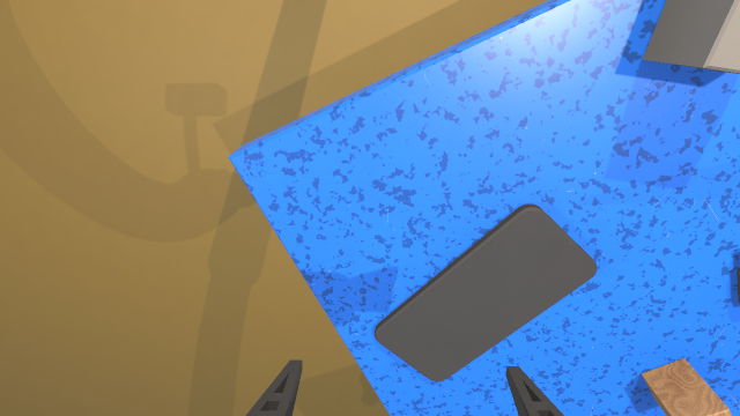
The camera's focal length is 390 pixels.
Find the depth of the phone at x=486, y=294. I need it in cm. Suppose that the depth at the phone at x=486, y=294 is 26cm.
26

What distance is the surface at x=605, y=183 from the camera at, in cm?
23.2

